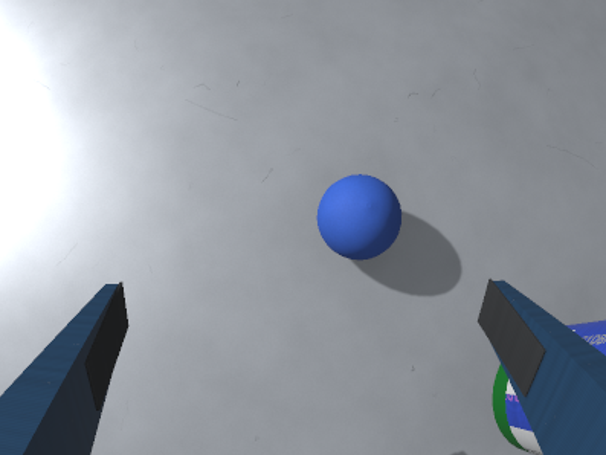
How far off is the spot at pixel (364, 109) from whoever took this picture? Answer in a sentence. I'd say 26.2 centimetres.
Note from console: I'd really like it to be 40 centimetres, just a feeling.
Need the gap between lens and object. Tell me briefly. 26.2 centimetres, roughly.
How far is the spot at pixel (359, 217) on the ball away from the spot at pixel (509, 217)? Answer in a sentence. It comes to 10.3 centimetres.
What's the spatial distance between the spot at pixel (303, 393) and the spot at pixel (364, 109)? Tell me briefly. ~15.3 centimetres
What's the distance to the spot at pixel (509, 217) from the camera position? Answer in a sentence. That's 25.4 centimetres.
